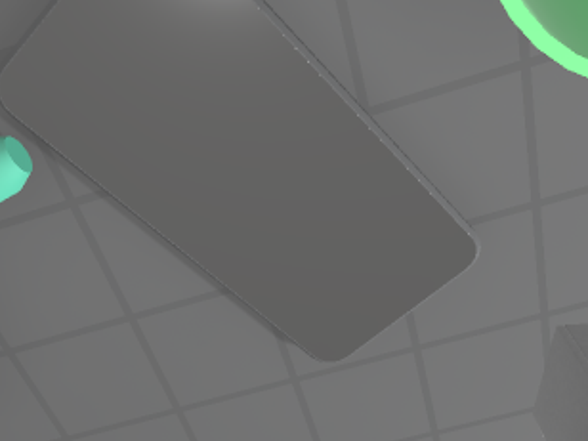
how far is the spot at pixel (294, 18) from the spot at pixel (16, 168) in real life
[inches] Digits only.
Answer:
3.8
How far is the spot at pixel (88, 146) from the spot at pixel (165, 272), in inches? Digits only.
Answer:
2.2
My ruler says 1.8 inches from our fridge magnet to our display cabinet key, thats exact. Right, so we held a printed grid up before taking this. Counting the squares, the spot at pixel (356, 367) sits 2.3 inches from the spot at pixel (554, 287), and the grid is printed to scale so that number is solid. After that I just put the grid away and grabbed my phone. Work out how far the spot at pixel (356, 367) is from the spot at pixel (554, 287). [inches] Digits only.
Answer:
2.3
